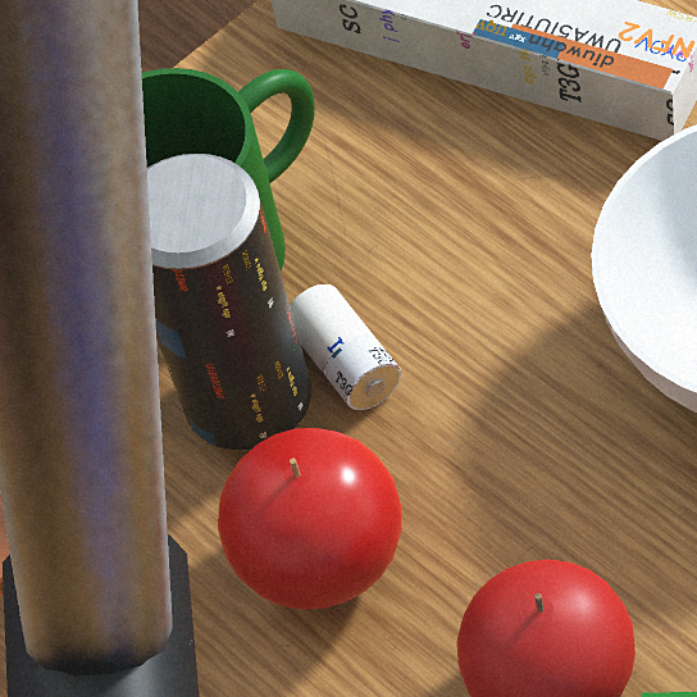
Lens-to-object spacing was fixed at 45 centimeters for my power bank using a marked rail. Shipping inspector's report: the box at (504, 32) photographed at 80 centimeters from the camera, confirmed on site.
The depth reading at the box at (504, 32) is 80 centimeters.
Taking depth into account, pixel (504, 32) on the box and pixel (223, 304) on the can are 17 centimeters apart.
